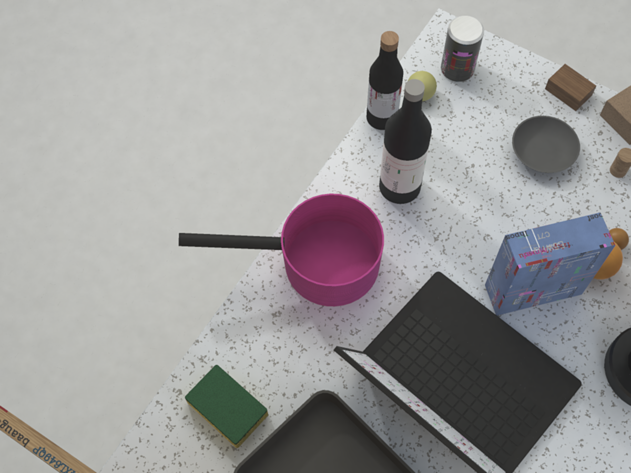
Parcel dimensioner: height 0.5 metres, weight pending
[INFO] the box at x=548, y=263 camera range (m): 1.3
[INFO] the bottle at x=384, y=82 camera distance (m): 1.5
